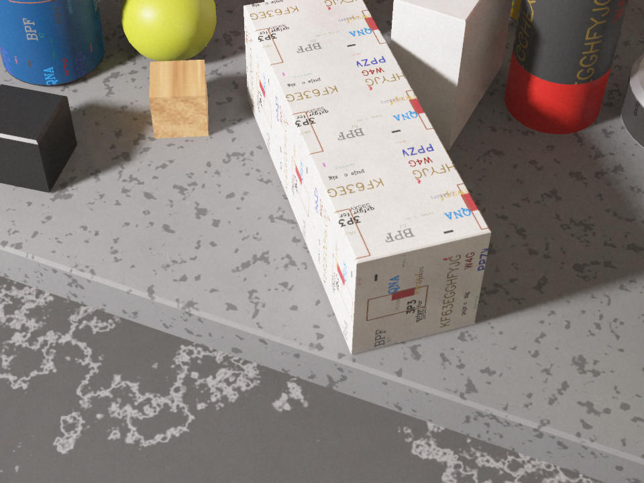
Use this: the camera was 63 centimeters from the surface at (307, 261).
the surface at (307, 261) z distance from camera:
63 centimeters
